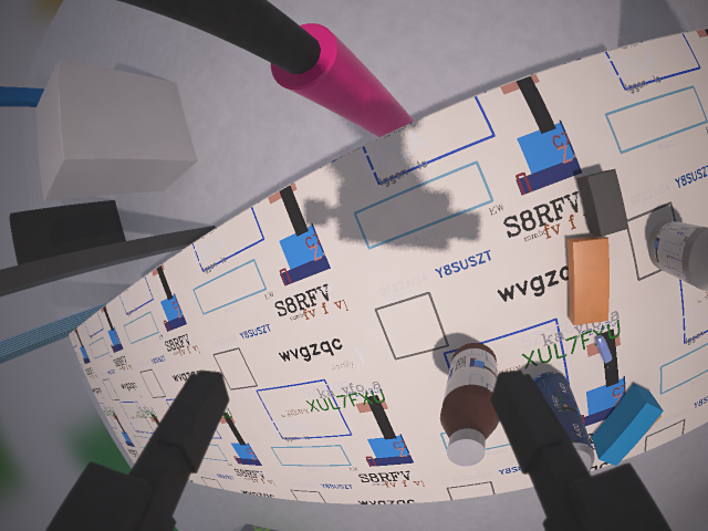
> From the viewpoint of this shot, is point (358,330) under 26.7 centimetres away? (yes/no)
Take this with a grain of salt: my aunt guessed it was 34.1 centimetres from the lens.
No
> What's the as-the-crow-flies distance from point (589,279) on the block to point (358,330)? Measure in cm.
A string stretched from point (589,279) on the block to point (358,330) would measure 26.7 centimetres.
